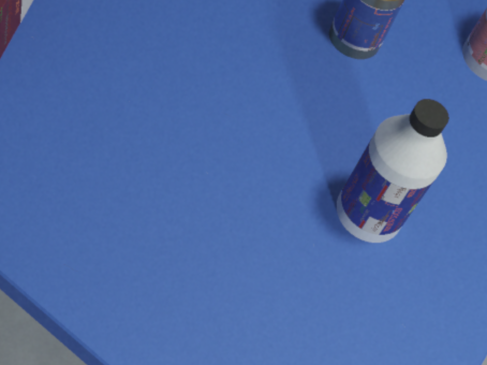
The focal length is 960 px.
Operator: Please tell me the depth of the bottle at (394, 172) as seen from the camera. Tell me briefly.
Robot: Around 80.2cm.
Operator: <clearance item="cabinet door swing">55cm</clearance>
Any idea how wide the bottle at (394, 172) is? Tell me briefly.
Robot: Roughly 6.2cm.
